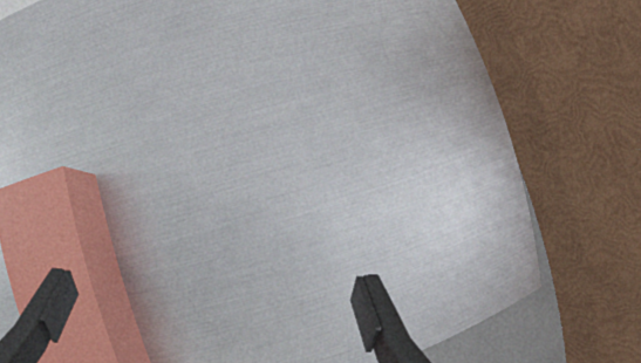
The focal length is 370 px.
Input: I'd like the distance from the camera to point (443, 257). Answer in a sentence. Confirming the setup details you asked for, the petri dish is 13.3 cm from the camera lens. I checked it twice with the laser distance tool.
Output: Point (443, 257) has a depth from the camera of 26 cm.
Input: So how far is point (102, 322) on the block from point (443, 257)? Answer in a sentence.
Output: A straight line from point (102, 322) on the block to point (443, 257) would be 23.3 cm long.
